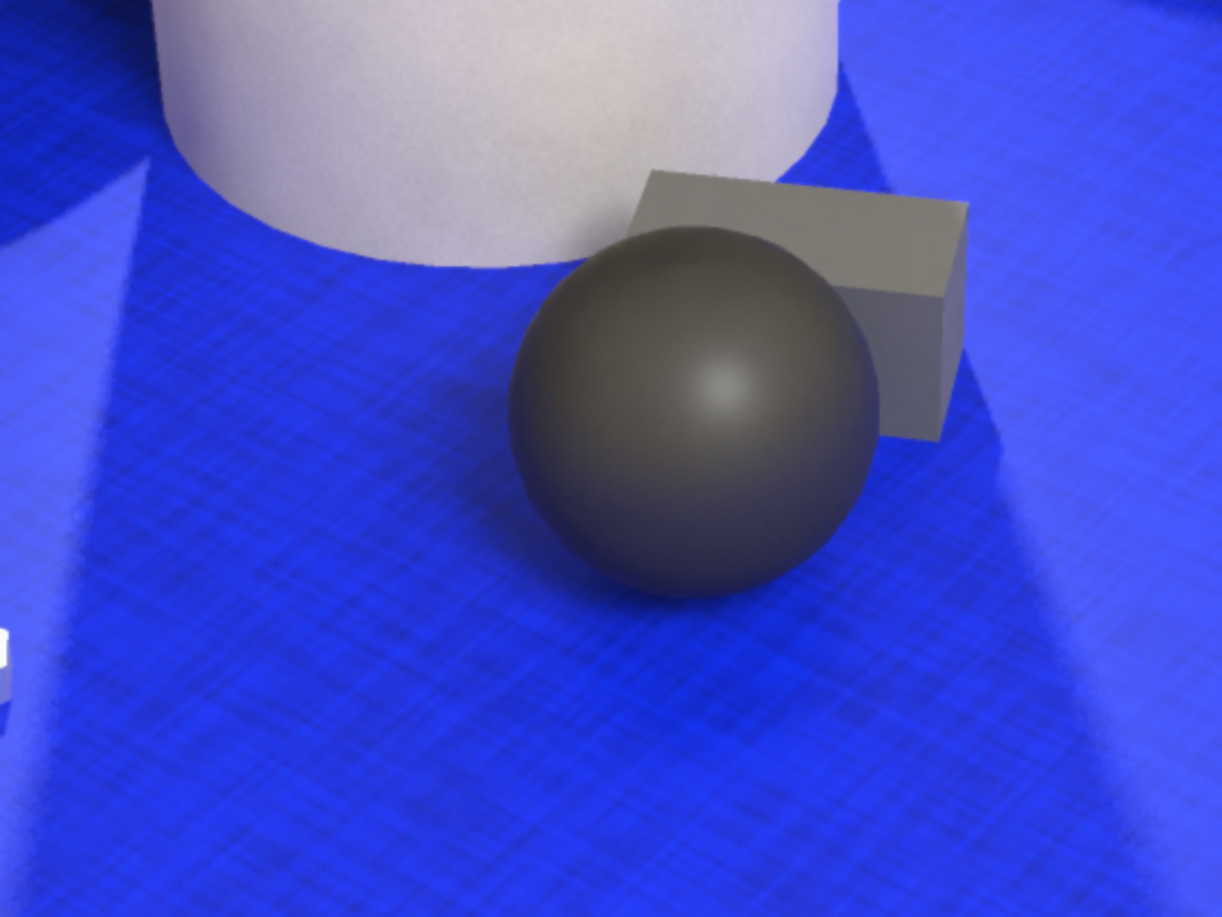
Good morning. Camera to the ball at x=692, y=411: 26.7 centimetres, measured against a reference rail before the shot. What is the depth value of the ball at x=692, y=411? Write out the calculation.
Distance from the camera ≈ 26.7 cm (your figure)
So the depth is 26.7 cm.
